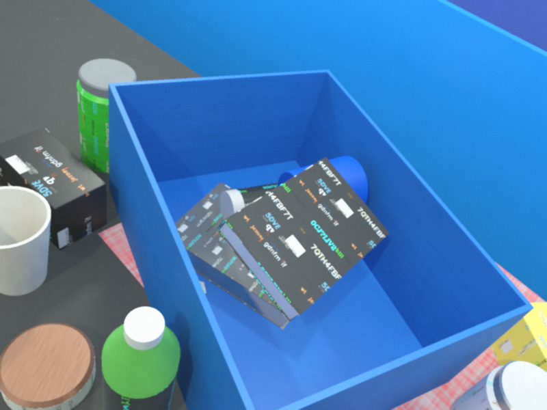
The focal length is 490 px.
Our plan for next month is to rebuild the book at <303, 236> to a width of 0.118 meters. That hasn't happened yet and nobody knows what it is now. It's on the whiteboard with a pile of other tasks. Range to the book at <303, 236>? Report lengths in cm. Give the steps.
True size ~ 11.7 cm
Opposite edges: (271, 190), (339, 278)
Apparent size = sqrt((339 - 271)**2 + (278 - 190)**2) = 111 px
Distance from the camera = focal length * true size / apparent size = 490 * 11.7 / 111 = 51.6 cm
